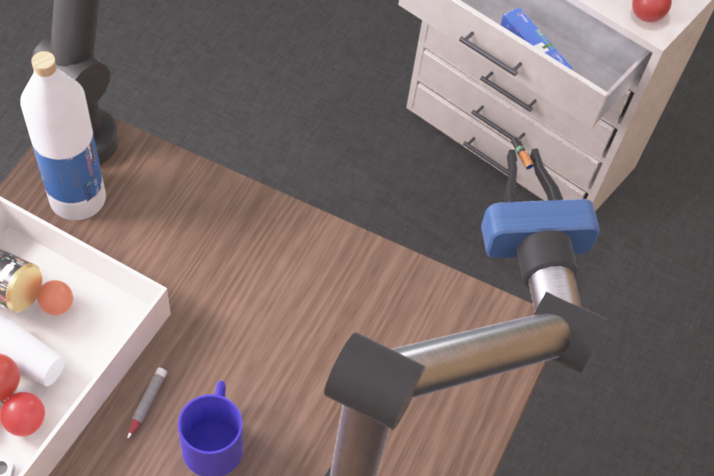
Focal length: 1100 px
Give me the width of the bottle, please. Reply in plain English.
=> In reality, the bottle is 0.3 feet wide.
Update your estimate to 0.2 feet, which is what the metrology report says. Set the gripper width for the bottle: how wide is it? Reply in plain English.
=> The width across the bottle works out to 0.2 feet.
